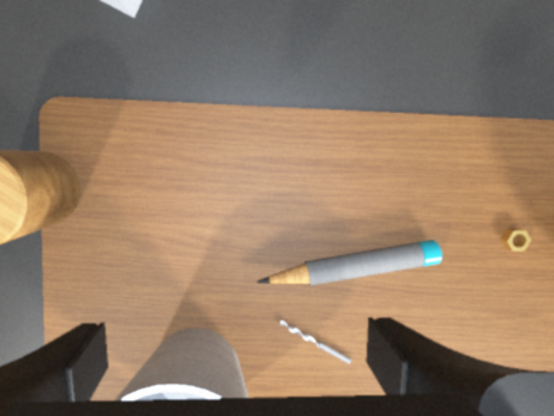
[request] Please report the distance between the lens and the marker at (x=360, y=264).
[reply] 23.2 centimeters
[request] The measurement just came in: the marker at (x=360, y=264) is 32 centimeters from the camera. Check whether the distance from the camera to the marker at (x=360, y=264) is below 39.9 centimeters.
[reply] yes
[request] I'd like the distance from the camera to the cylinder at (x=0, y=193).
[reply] 22.1 centimeters
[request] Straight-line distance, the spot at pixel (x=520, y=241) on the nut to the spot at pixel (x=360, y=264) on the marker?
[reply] 14.6 centimeters
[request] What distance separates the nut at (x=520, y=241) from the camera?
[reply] 34.9 centimeters
